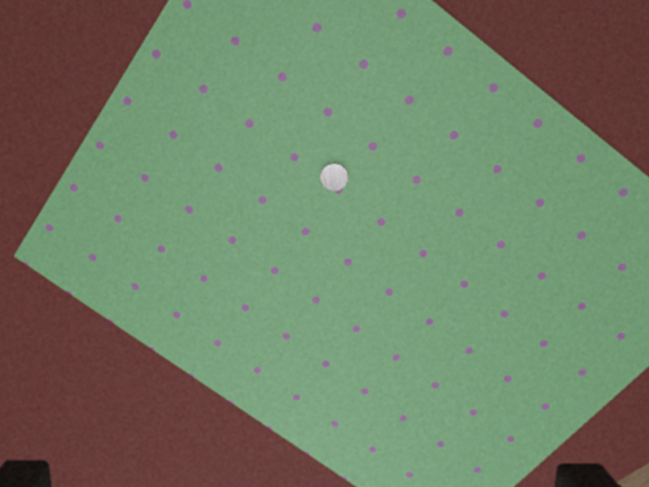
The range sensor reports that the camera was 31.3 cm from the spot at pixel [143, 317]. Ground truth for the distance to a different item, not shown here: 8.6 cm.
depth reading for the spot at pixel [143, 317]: 31.3 cm
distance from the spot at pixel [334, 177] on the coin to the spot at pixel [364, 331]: 9.1 cm
